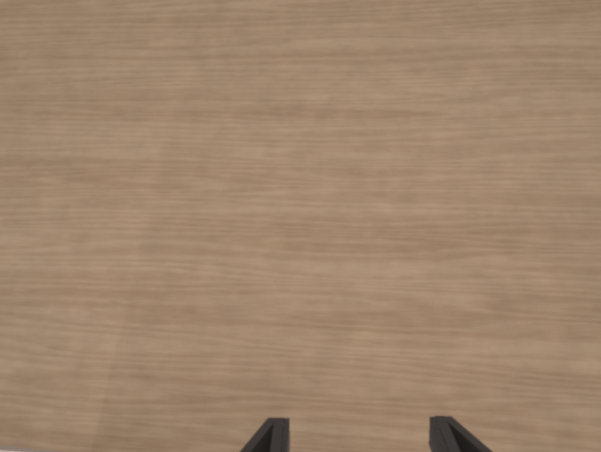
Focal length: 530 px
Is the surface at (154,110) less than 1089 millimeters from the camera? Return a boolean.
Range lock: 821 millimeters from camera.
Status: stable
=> True
